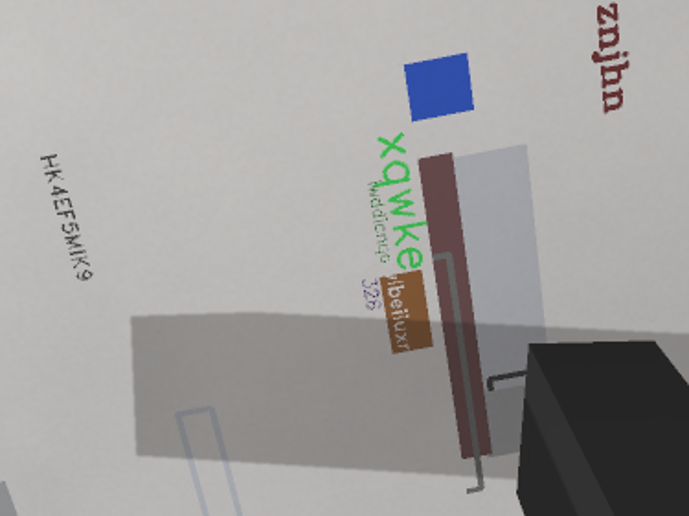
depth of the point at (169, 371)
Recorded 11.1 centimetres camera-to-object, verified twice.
11.1 centimetres

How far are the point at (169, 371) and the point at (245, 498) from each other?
2.1 centimetres

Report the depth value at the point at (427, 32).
9.9 centimetres

